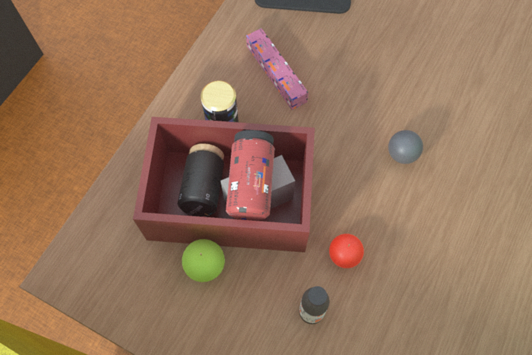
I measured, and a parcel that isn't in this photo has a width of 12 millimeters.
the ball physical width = 64 millimeters
